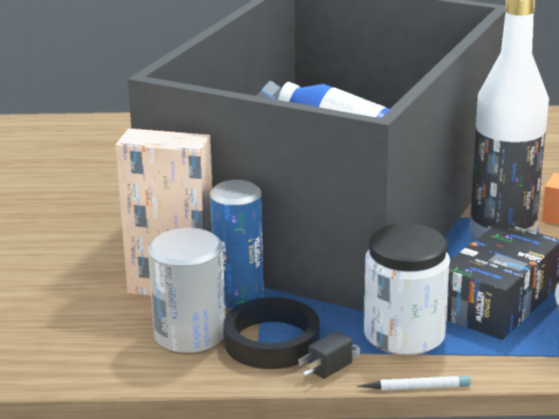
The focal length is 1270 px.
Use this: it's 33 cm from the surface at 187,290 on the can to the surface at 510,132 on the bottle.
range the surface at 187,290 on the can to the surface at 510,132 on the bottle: 33 cm
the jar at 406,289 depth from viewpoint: 104 cm
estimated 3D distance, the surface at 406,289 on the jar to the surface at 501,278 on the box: 10 cm
